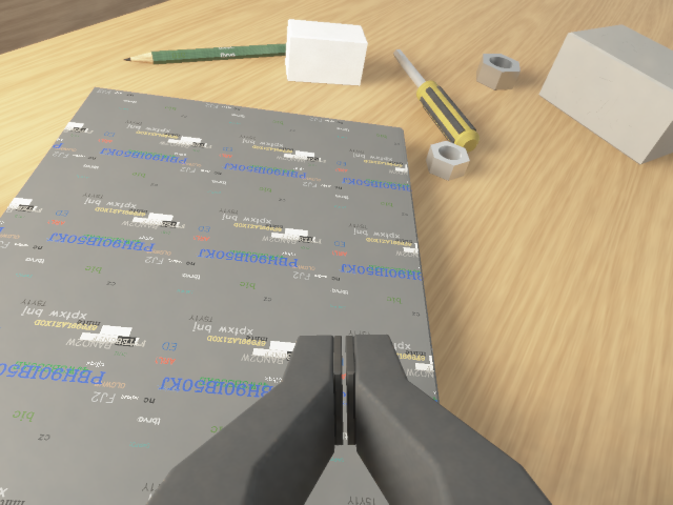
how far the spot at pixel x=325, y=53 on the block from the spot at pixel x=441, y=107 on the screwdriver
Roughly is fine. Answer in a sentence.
That's roughly 3in.
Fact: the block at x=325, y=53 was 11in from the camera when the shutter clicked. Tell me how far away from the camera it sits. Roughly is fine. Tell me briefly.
From what you told me, 11in.
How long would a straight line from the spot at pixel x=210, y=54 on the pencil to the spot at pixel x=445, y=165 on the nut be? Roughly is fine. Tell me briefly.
6in
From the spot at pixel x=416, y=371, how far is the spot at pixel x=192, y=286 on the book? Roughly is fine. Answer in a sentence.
I get 3in.
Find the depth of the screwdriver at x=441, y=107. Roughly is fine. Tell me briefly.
11in.
